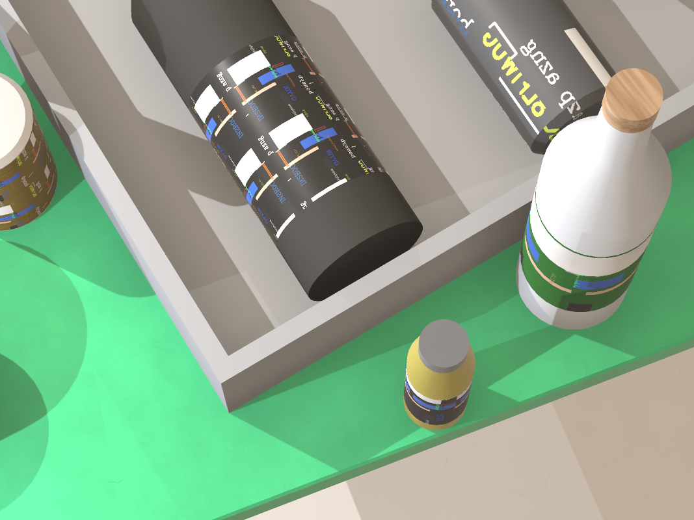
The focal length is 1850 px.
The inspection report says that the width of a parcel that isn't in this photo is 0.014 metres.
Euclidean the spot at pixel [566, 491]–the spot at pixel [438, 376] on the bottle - 0.988 metres.
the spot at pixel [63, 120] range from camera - 1.212 metres.
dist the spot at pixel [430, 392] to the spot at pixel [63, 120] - 0.303 metres.
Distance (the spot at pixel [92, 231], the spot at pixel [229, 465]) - 0.189 metres.
